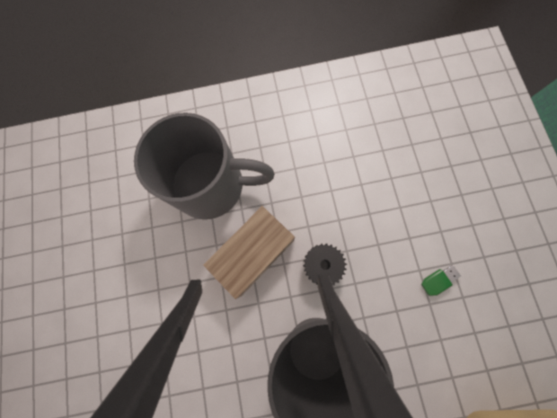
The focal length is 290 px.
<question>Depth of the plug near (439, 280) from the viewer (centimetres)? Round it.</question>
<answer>28 centimetres.</answer>
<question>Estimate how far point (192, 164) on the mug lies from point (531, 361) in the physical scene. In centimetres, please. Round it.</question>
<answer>38 centimetres.</answer>
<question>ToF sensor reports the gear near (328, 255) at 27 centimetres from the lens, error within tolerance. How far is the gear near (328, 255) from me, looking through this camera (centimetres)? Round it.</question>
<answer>27 centimetres.</answer>
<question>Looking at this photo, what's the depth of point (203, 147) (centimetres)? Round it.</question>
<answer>31 centimetres.</answer>
